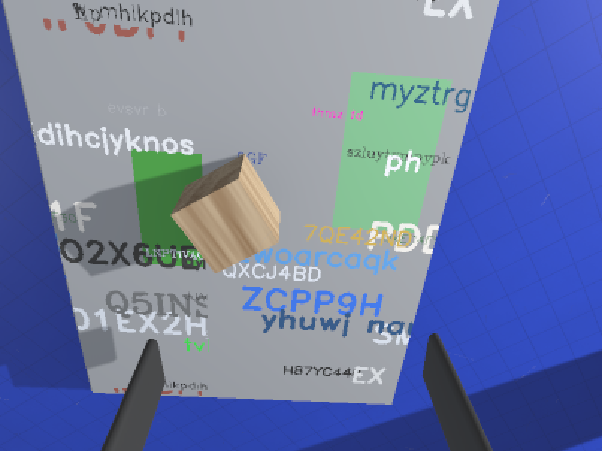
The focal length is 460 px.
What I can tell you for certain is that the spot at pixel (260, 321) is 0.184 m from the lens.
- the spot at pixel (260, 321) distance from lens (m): 0.184
